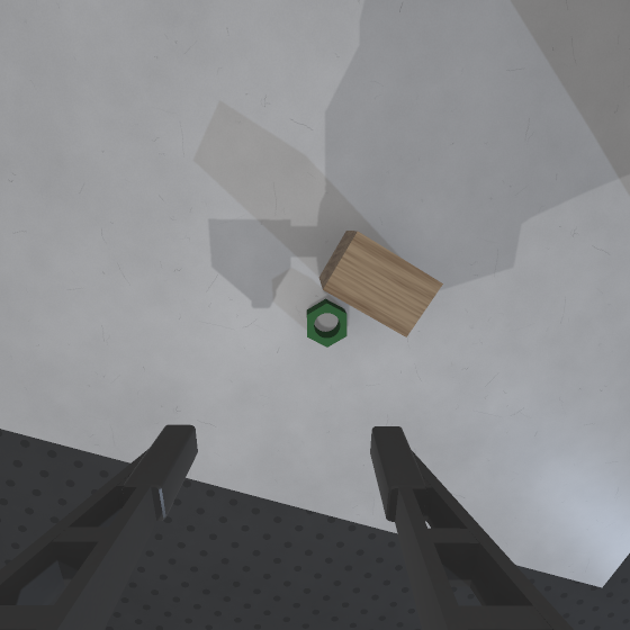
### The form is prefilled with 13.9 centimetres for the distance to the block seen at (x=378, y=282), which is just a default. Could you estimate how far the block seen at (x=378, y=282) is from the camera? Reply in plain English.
The block seen at (x=378, y=282) is at a depth of 16.5 centimetres.

